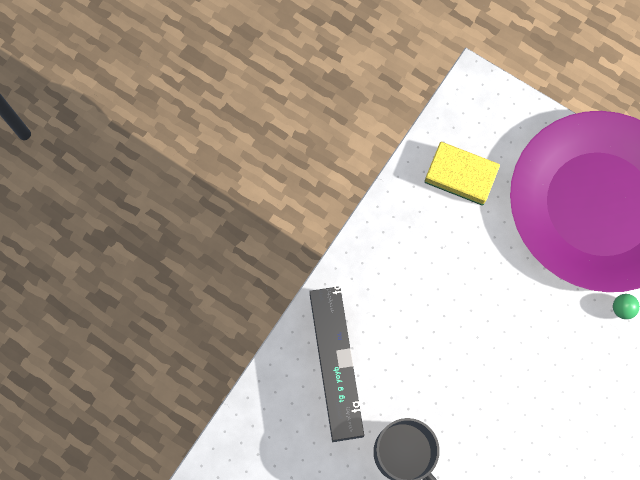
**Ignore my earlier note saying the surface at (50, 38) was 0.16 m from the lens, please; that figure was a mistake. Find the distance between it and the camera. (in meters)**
2.18 m

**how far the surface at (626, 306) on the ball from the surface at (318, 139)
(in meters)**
0.95 m

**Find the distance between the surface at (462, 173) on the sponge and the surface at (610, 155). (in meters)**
0.22 m

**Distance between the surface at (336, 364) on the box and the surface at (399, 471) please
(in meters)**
0.17 m

